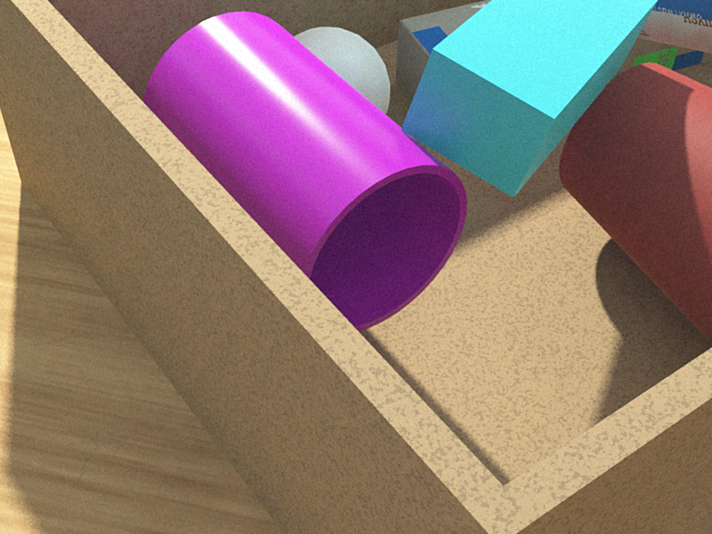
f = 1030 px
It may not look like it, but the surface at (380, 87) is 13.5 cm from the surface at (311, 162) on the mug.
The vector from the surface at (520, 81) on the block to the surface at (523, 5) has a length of 4.8 cm.
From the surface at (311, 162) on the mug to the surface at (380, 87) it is 13.5 cm.
